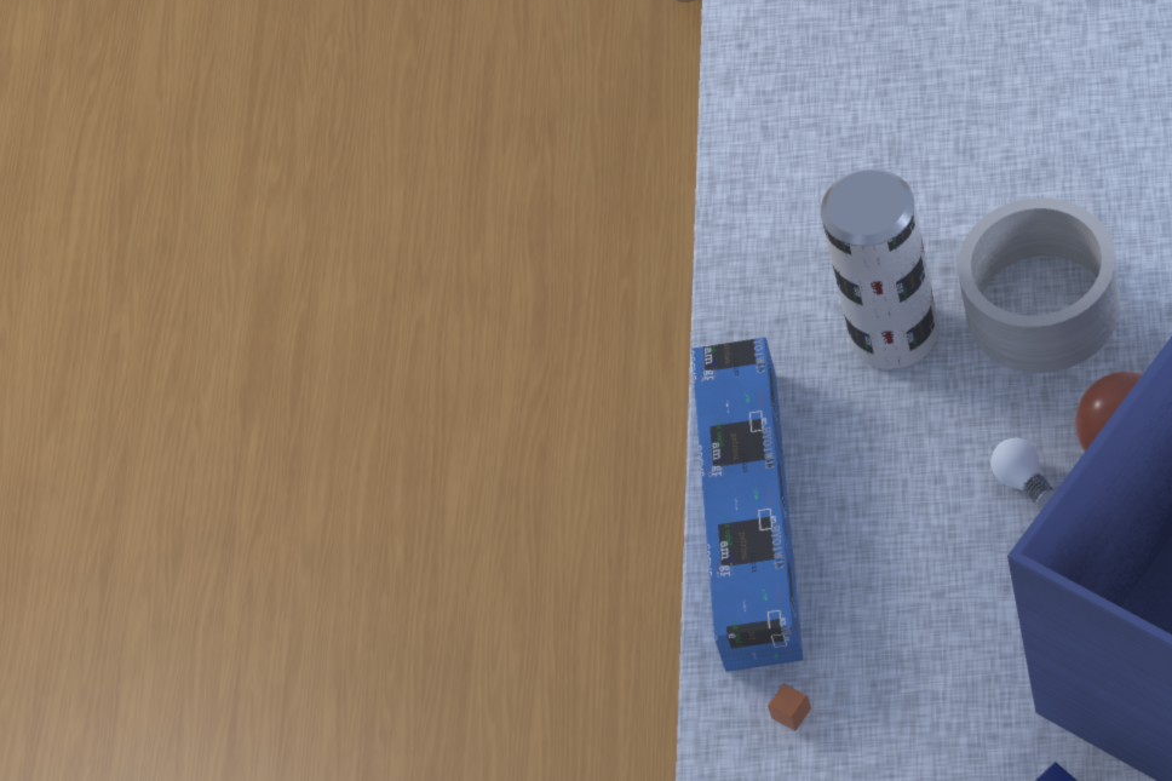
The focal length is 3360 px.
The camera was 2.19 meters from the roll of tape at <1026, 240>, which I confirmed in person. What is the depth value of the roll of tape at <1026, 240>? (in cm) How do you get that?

Distance from the camera = 219.0 cm (from the question)
So the depth is 219.0 cm.
